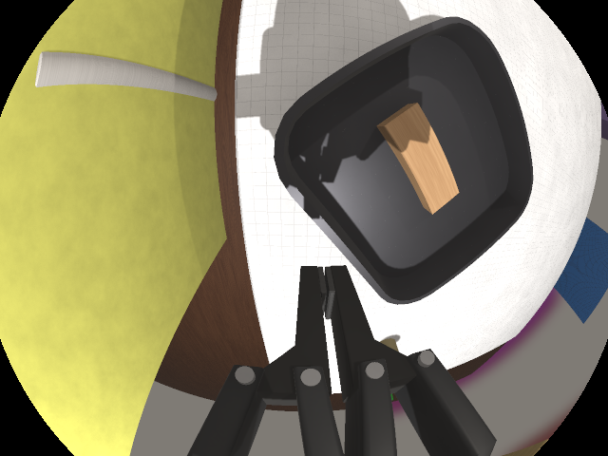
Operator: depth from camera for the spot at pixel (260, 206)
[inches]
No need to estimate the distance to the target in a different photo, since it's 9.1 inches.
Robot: 5.7 inches.
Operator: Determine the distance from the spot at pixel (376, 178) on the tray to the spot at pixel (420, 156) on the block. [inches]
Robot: 1.4 inches.
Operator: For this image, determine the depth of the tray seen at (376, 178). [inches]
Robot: 5.2 inches.
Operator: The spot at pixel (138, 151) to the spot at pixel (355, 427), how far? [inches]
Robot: 21.6 inches.
